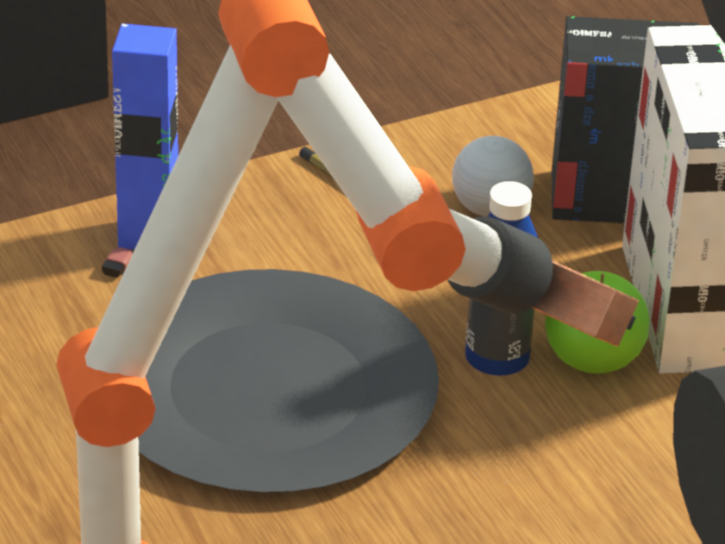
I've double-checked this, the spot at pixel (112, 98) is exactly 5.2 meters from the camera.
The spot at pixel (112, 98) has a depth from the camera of 5.2 meters.
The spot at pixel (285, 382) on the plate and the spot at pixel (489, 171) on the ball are 0.37 meters apart.
